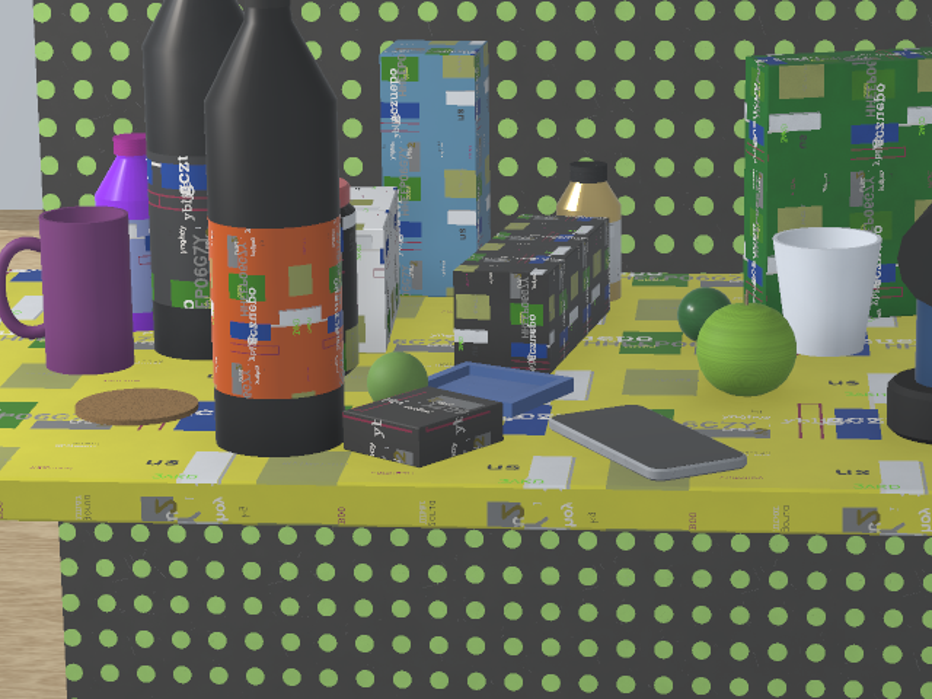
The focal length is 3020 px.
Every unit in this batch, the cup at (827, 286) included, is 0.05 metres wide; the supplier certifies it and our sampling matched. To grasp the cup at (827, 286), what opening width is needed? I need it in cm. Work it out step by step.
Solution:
Real size ≈ 5.0 cm (given)
Answer: 5.0 cm
